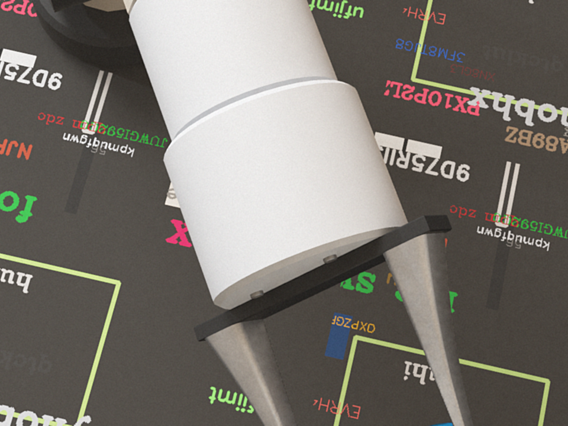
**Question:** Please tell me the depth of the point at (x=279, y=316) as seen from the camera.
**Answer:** about 82cm

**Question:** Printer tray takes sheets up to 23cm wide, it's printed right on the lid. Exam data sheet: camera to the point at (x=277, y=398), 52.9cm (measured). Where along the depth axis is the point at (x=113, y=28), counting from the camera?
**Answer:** about 89.1cm

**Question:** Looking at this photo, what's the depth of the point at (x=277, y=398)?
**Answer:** 52.9cm

